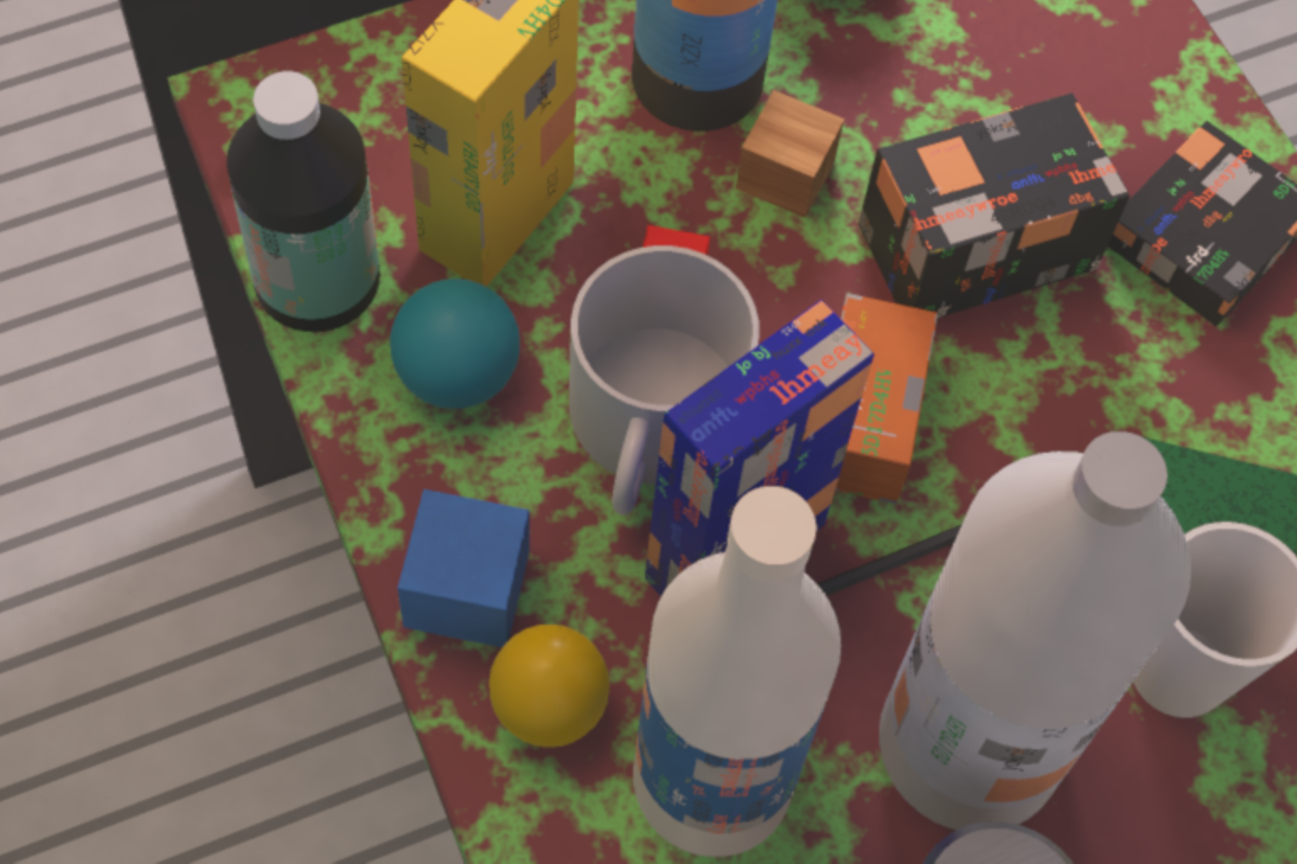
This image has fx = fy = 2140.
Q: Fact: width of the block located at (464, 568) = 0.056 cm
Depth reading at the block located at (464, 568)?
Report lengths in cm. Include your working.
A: 0.056 cm can't be right, so I'll go by the picture.
True size ~ 5.6 cm
Endpoints: (406, 556), (521, 580)
Size in the image = sqrt((521 - 406)**2 + (580 - 556)**2) = 117 px
Depth = focal length * true size / size in the image = 2140 * 5.6 / 117 = 102.4 cm
